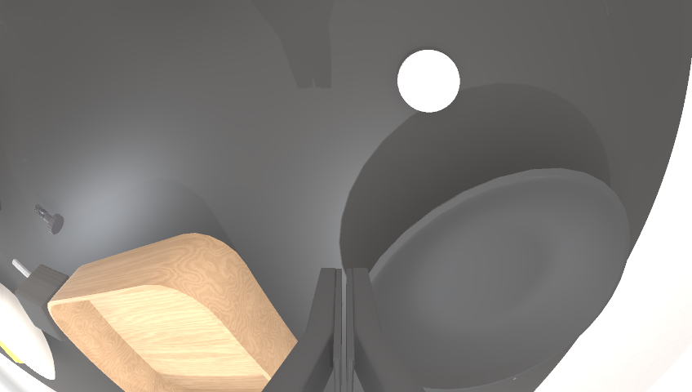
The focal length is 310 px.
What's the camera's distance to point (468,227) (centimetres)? 14
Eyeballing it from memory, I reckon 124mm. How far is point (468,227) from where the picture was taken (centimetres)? 14
